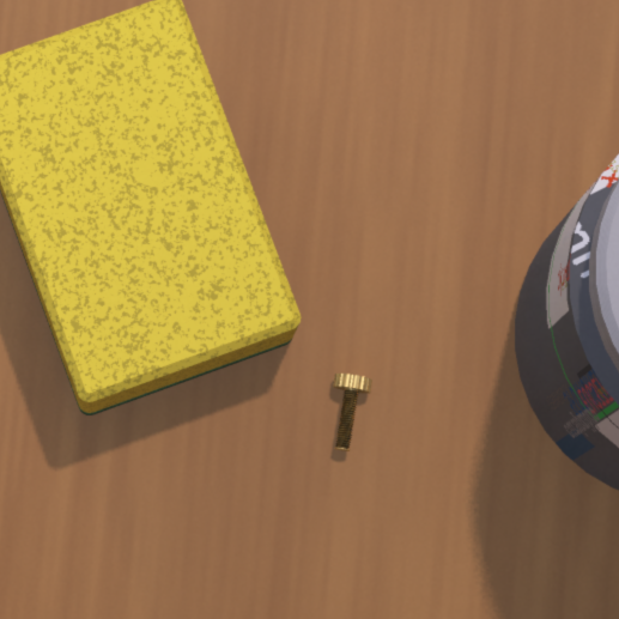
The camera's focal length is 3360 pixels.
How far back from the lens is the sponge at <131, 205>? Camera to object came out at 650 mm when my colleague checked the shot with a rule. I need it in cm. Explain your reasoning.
Depth: about 65.0 cm (as stated)
There's nothing to calculate: the depth is 65.0 cm.
